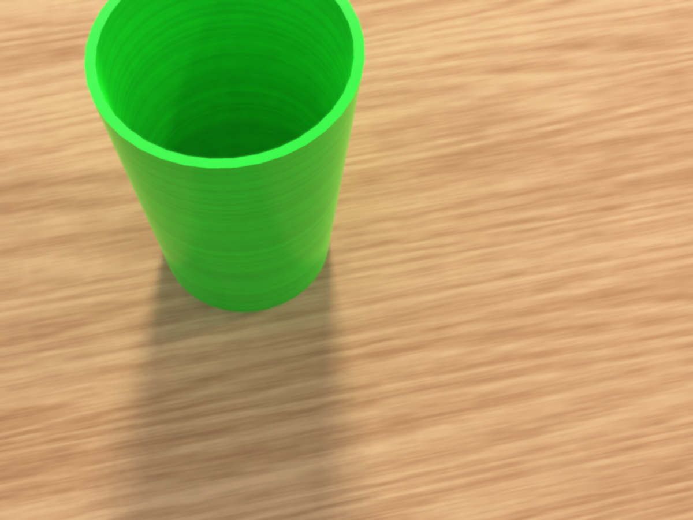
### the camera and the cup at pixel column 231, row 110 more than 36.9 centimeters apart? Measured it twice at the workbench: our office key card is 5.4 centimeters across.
Yes.

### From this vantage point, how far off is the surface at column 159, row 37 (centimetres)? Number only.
45.1

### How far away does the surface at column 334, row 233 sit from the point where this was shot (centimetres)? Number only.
50.4

